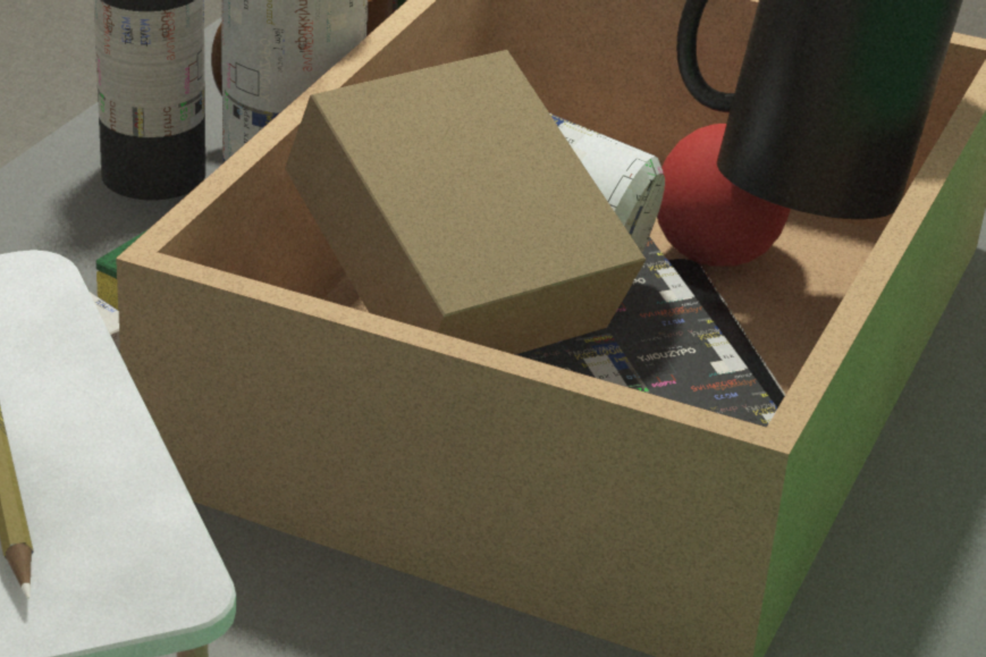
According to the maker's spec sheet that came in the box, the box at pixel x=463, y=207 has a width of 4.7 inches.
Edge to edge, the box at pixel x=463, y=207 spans 4.7 inches.
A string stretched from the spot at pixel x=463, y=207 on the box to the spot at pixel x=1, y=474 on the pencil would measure 14.9 inches.
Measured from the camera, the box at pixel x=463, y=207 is 38.4 inches away.
